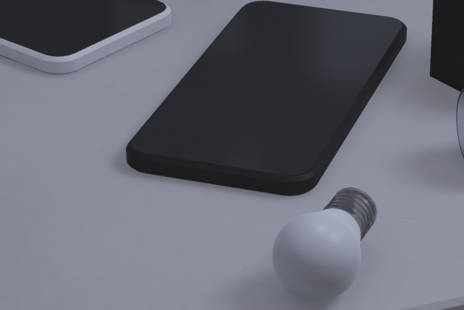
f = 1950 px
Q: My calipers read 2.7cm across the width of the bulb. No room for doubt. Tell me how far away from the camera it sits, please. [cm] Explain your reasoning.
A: Physical size = 2.7 cm, as given
Edges: (282, 228), (360, 254)
Size in the image = sqrt((360 - 282)**2 + (254 - 228)**2) = 82 px
Depth = focal length * physical size / size in the image = 1950 * 2.7 / 82 = 64.2 cm
